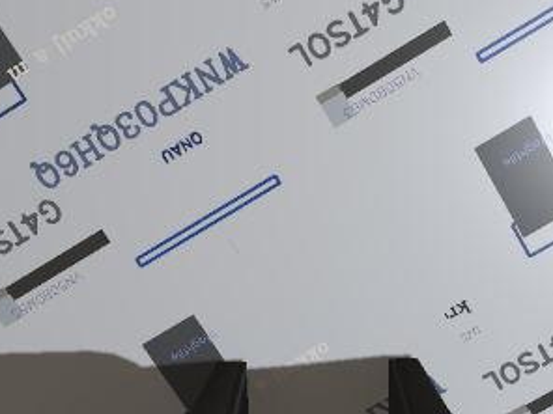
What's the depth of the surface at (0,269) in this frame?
4.9 in
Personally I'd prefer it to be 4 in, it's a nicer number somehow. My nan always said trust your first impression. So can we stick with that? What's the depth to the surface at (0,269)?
4.9 in
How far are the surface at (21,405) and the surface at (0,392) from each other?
0.2 in
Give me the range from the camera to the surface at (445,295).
4.8 in
